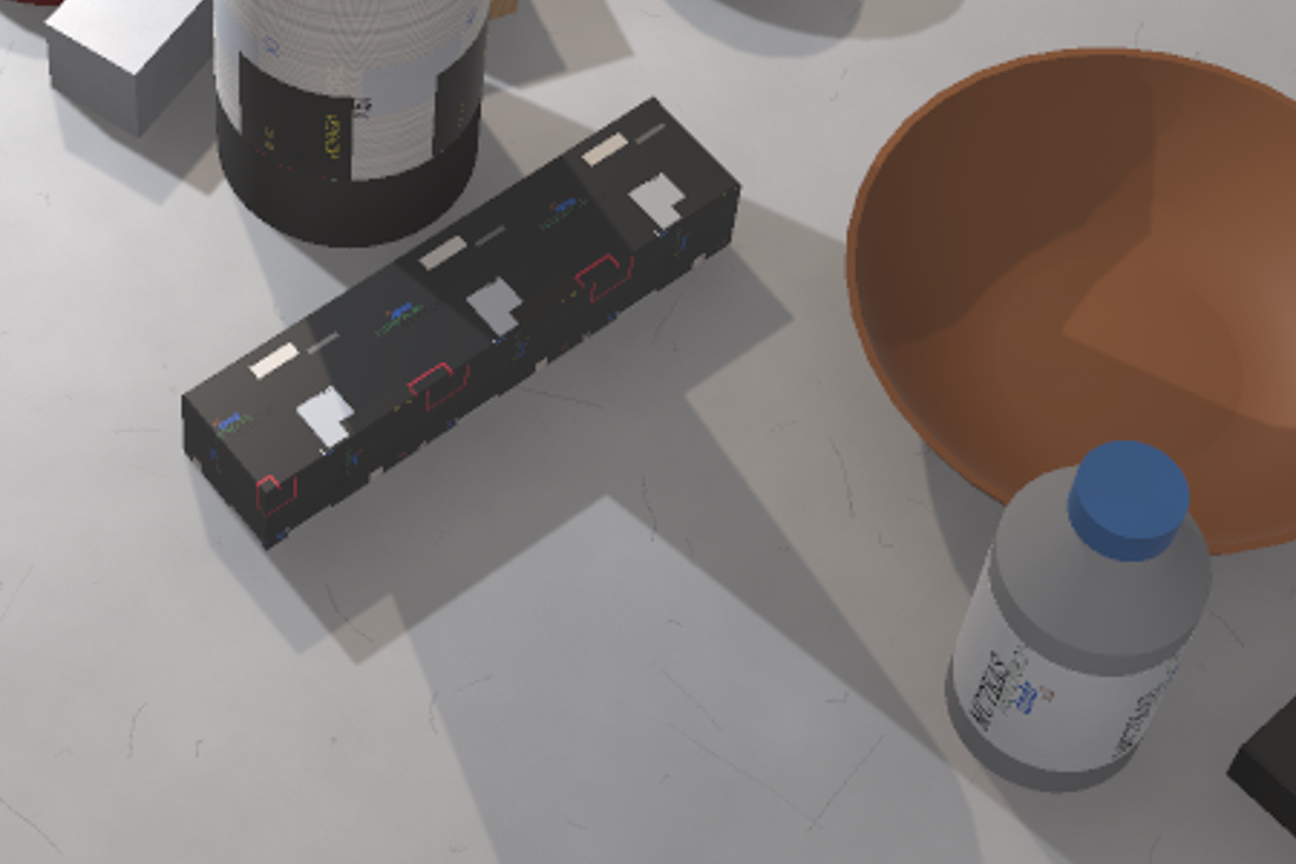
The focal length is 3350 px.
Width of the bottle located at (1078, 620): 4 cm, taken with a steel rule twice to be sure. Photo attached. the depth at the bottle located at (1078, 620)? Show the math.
Actual size ~ 4.0 cm, as given
Edges: (984, 570), (1178, 658)
Size in the image = sqrt((1178 - 984)**2 + (658 - 570)**2) = 213 px
Depth = focal length * actual size / size in the image = 3350 * 4.0 / 213 = 62.9 cm
